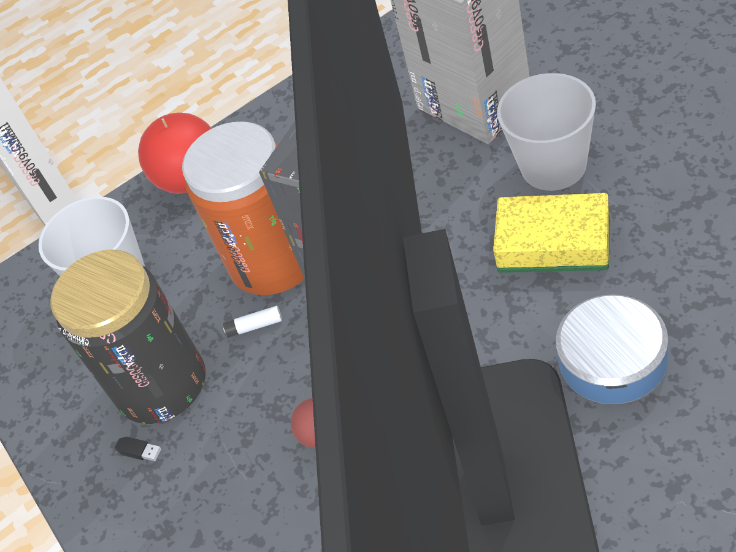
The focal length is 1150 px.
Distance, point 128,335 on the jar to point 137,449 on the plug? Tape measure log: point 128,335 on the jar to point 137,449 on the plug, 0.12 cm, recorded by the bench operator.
I think there's been a mix-up: it looks like 0.122 metres, not 0.12 cm.
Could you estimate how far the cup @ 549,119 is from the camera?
1.045 metres
